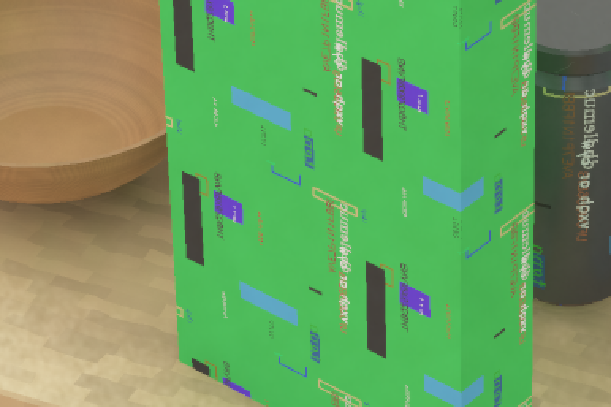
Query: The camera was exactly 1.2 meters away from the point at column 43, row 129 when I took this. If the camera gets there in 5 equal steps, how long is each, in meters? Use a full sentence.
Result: It works out to 0.24 meters.
